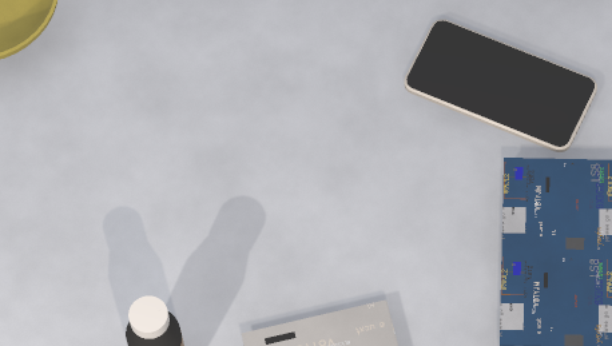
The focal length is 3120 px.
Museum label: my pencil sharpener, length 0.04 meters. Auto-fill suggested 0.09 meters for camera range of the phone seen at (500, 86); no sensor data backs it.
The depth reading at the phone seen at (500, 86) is 2.55 meters.
